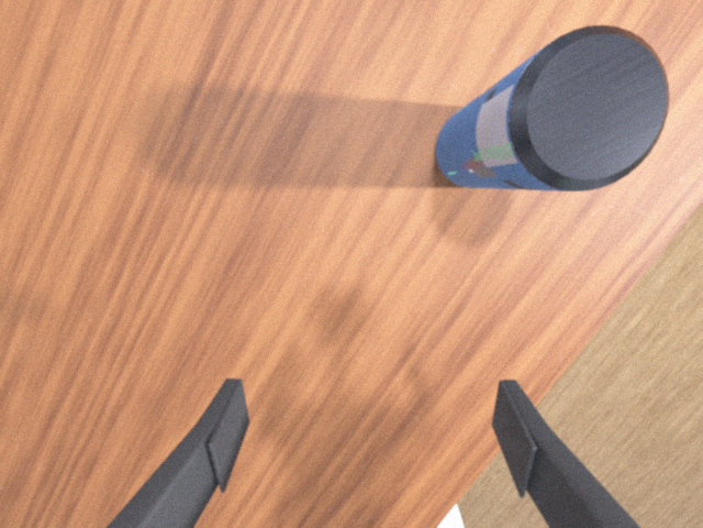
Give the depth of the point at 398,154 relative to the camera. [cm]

25.2 cm.

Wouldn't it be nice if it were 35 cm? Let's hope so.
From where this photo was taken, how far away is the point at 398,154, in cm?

25.2 cm.

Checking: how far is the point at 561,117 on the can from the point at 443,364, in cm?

21 cm.

